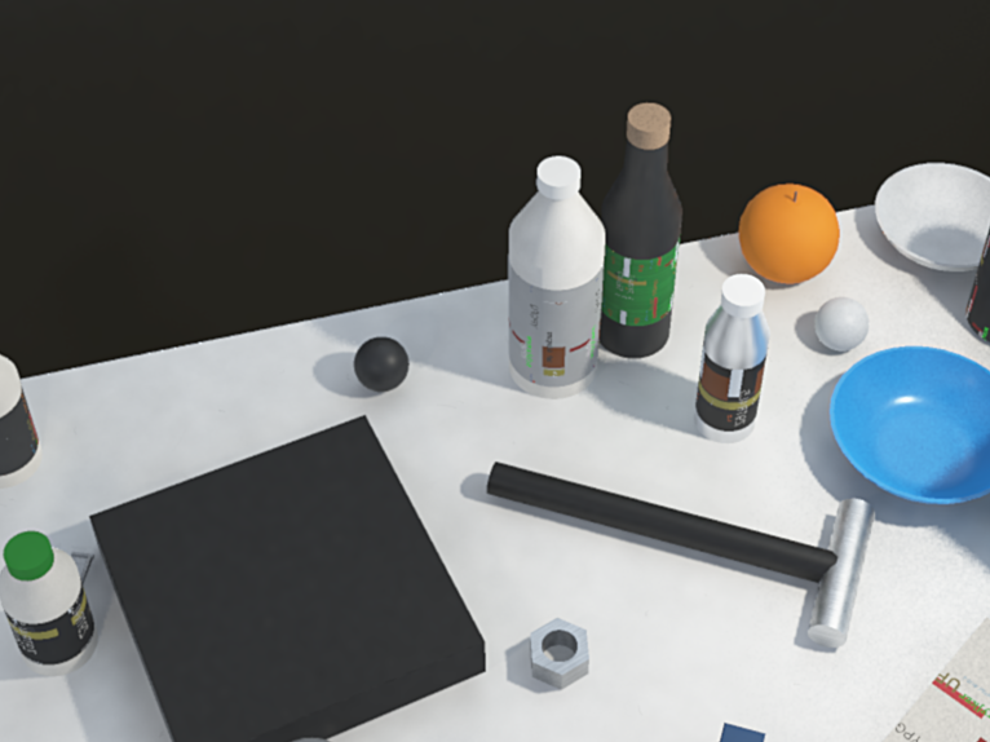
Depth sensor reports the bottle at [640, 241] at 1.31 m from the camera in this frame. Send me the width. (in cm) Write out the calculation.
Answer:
Depth ≈ 131.0 cm, as given
Opposite edges: (605, 230), (678, 231)
Span in pixels = √((678 − 605)² + (231 − 230)²) = 73 px
Focal length ≈ 1780 px
Real span = depth × span in pixels / focal length = 131.0 × 73 / 1780 = 5.4 cm
